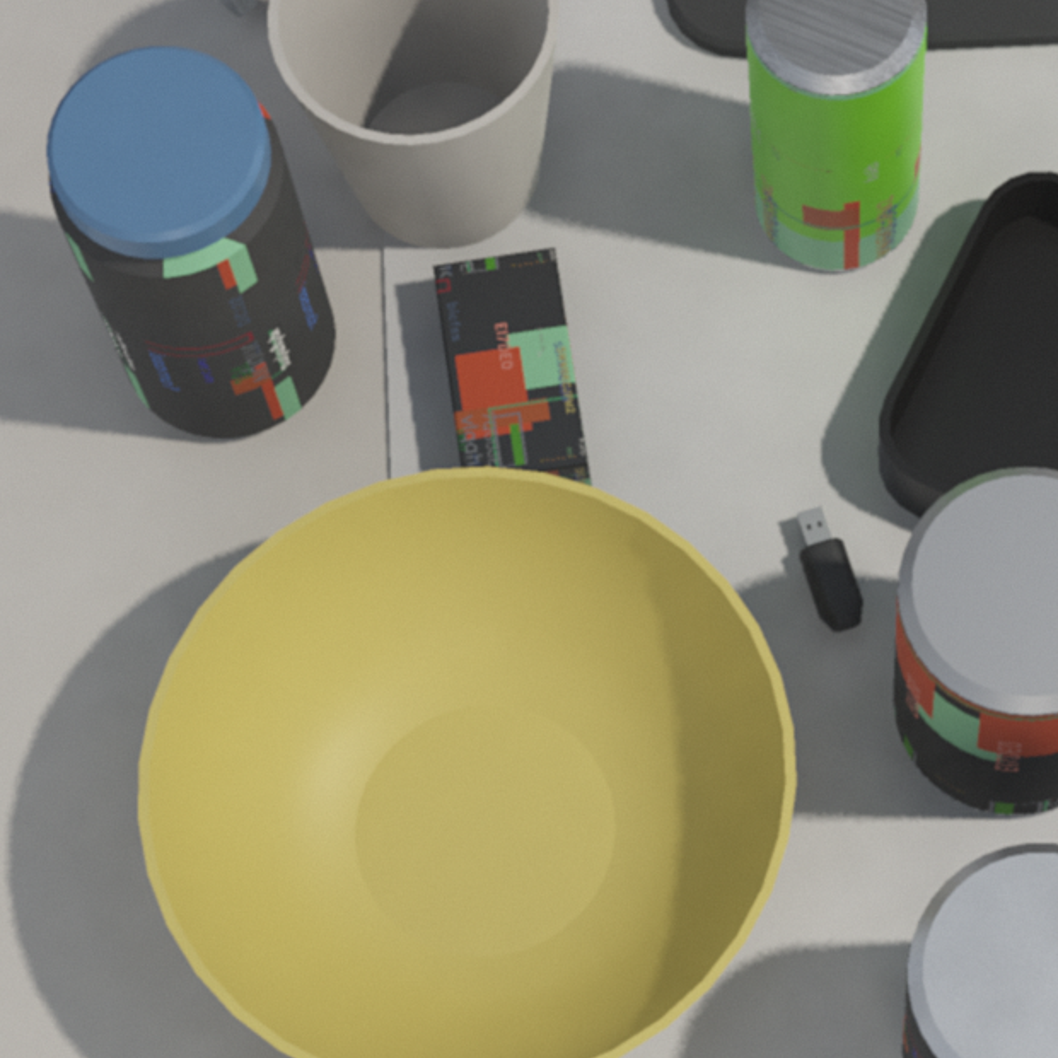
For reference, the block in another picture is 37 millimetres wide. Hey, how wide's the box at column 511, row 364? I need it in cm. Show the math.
Distance ~ 120.7 cm
Edges: (448, 385), (571, 366)
Size in pixels = sqrt((571 - 448)**2 + (385 - 366)**2) = 124 px
Focal length ~ 3870 px
True size = distance * size in pixels / focal length = 120.7 * 124 / 3870 = 3.9 cm
